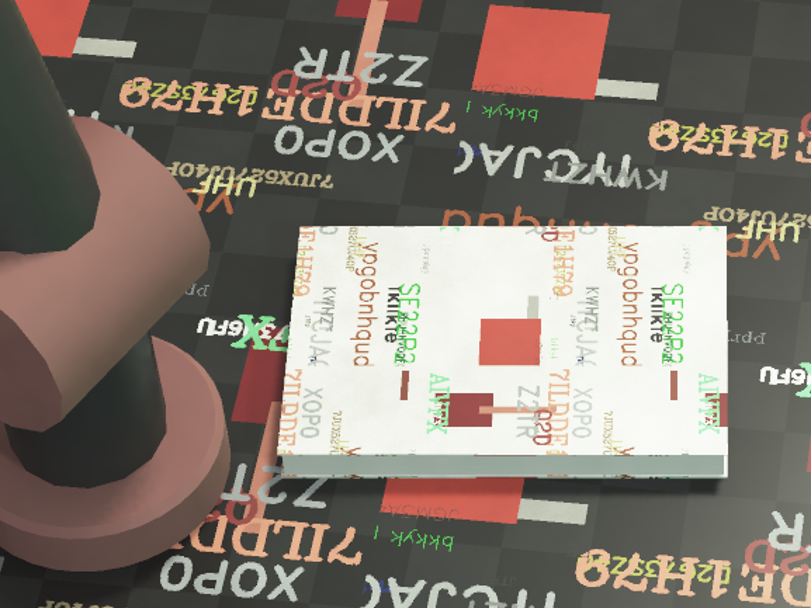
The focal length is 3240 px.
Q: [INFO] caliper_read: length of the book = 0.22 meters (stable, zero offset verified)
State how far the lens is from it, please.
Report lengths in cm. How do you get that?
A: True span ≈ 22.0 cm (given)
Edges: (288, 352), (725, 352)
Span in pixels = 725 - 288 = 437 px
Depth = focal length * true span / span in pixels = 3240 * 22.0 / 437 = 163.1 cm
